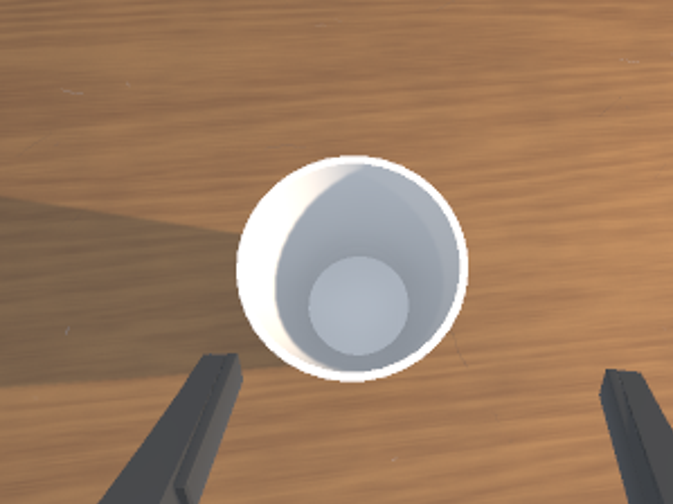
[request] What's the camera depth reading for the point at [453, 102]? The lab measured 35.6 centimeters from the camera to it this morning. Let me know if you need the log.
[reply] 35.6 centimeters
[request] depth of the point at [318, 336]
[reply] about 32.3 centimeters
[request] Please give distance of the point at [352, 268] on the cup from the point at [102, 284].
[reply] about 13 centimeters
